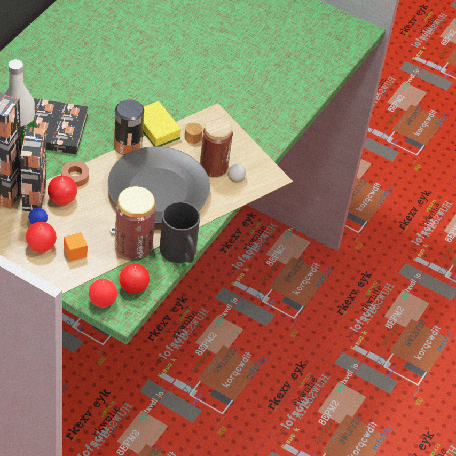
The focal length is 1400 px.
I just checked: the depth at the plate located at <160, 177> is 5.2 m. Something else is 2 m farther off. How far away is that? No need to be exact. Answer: That comes to 7.2 m.
